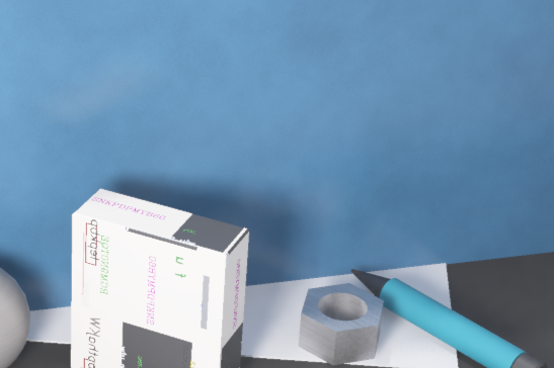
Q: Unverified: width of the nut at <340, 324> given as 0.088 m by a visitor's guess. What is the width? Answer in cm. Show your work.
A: Depth ≈ 80.7 cm
Edge pixels: (301, 319), (380, 328)
Apparent size = √((380 - 301)² + (328 - 319)²) = 80 px
Focal length ≈ 1640 px
Physical size = depth · apparent size / focal length = 80.7 · 80 / 1640 = 3.9 cm
